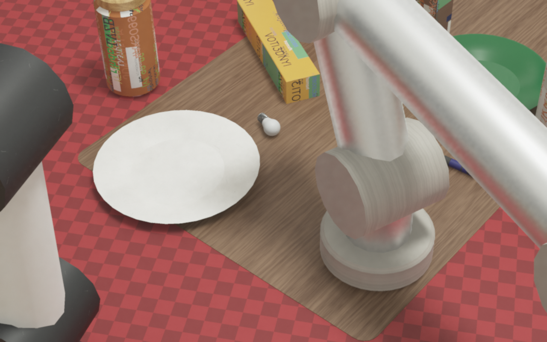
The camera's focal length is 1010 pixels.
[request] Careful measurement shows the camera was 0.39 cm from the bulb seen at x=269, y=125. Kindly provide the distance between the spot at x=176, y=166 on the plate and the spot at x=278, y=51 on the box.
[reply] Around 22.2 cm, point to point.
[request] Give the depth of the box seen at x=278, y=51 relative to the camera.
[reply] Roughly 130.2 cm from the viewpoint.
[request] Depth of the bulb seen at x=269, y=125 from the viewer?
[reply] I think there's been a mix-up: it looks like 122.3 cm, not 0.39 cm.
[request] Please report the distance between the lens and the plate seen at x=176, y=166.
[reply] The plate seen at x=176, y=166 sits about 119.4 cm away.
